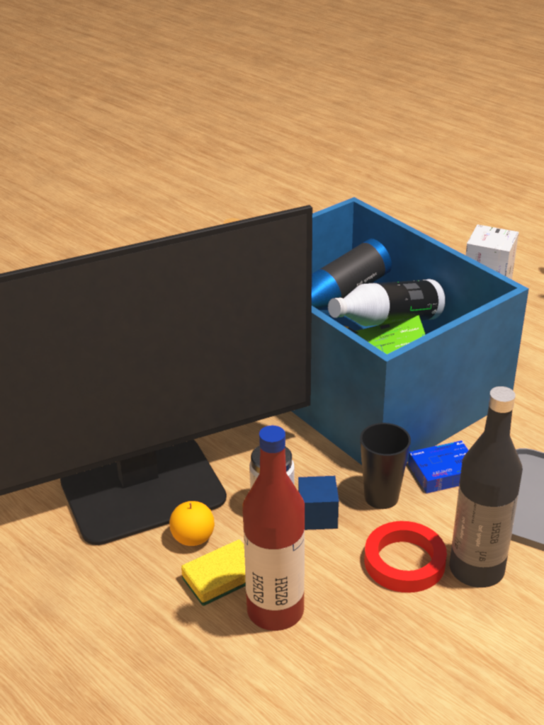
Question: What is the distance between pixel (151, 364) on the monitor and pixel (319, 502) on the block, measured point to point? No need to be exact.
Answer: Close to 0.3 metres.

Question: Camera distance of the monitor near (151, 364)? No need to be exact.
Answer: That's 1.4 metres.

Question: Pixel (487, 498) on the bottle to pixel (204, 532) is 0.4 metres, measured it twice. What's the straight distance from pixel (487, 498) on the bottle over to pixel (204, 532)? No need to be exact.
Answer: I get 0.4 metres.

